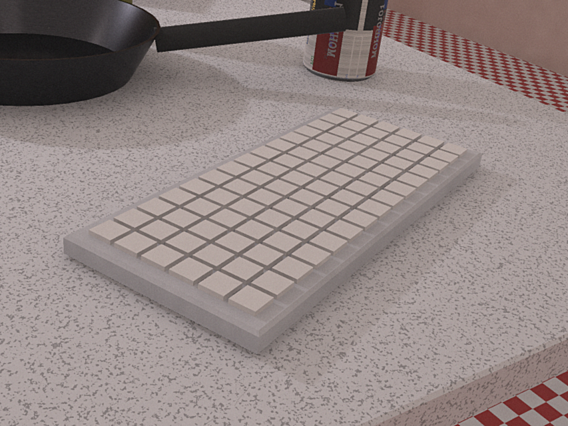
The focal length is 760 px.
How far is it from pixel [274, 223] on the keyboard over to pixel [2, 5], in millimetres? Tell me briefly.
It comes to 458 mm.
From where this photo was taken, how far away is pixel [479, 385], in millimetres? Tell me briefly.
I'd estimate 373 mm.
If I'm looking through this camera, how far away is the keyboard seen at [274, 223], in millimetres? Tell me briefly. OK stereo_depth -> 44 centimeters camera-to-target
440 mm from the camera.
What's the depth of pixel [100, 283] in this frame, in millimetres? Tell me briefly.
396 mm from the camera.
